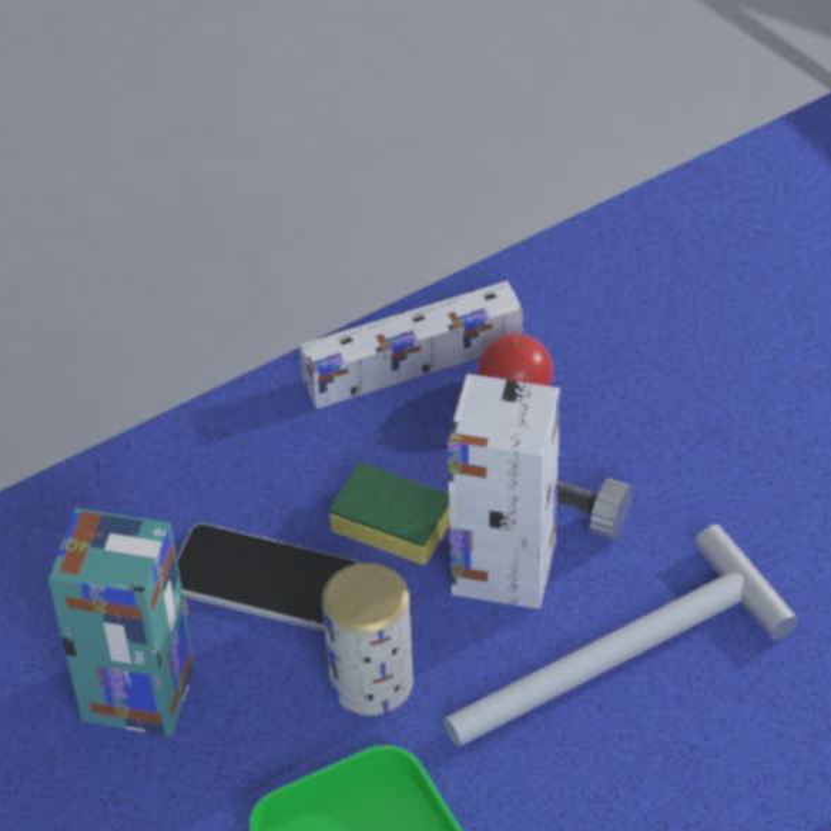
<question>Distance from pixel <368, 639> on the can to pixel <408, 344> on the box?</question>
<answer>My estimate is 0.36m.</answer>
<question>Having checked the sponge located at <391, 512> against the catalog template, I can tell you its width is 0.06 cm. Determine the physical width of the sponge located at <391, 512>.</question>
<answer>About 0.06m, going by the photo. Is 0.06 cm a typo?</answer>
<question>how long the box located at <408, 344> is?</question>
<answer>Around 0.2m long.</answer>
